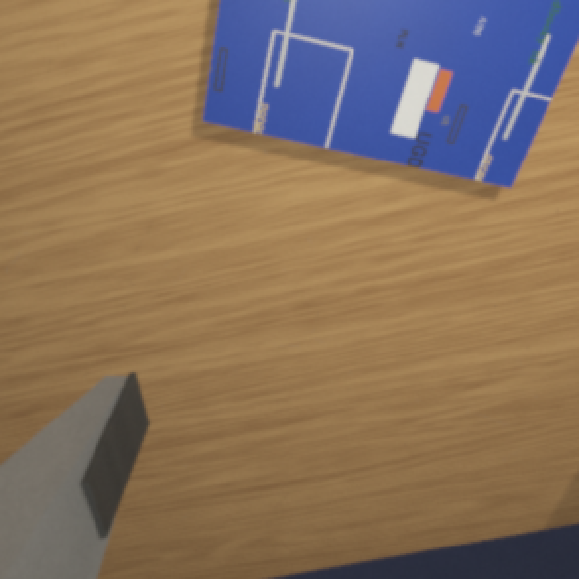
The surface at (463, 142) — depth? 14.9 inches
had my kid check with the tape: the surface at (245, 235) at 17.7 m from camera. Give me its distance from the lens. Roughly 17.7 inches. The 17.7 m figure must have the wrong number or unit.
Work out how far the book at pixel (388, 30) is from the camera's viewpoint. 13 inches
